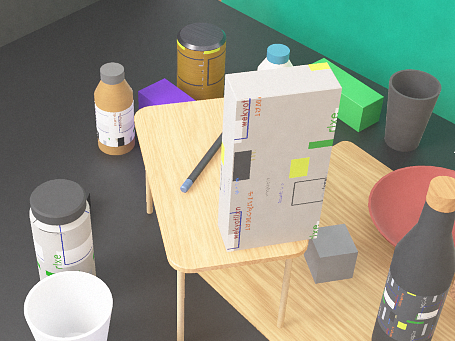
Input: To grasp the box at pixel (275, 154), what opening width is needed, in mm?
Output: 96 mm
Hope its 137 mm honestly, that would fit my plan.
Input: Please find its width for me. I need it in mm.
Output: 96 mm
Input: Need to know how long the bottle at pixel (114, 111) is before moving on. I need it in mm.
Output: 128 mm
